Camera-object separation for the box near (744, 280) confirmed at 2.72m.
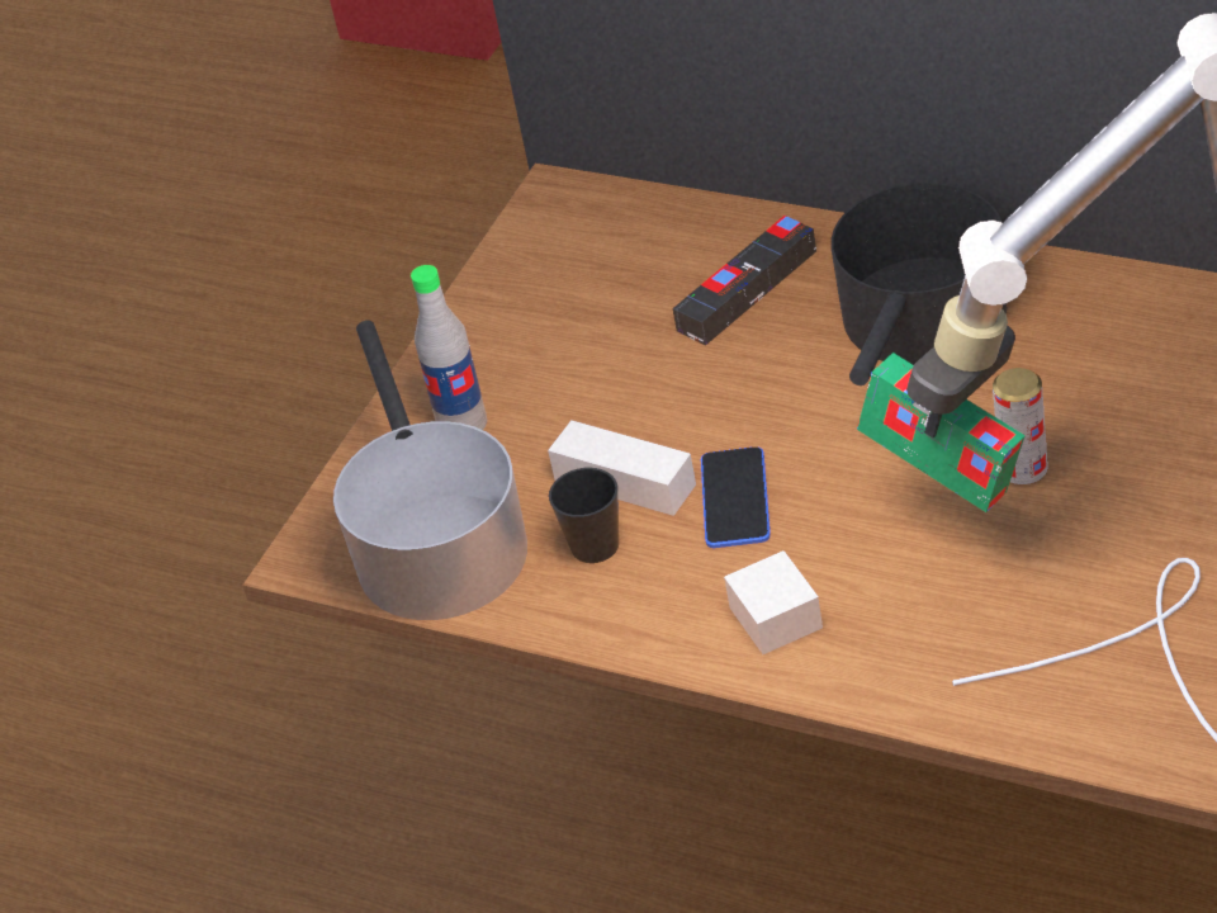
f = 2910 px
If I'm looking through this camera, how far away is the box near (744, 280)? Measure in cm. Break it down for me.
Distance = 272.0 cm, as given
There's nothing to calculate: the depth is 272.0 cm.
